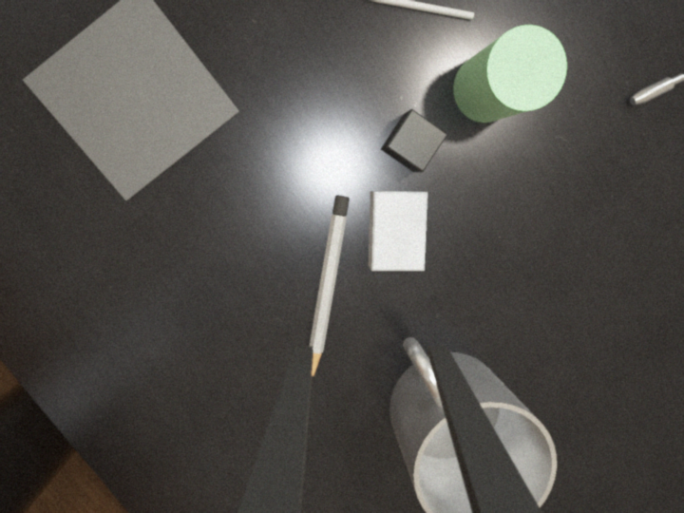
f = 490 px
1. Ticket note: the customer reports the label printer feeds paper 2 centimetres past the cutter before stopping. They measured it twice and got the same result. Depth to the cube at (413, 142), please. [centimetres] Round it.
32 centimetres
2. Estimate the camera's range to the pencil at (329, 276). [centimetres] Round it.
35 centimetres
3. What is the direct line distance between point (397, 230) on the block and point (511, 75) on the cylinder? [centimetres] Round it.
12 centimetres
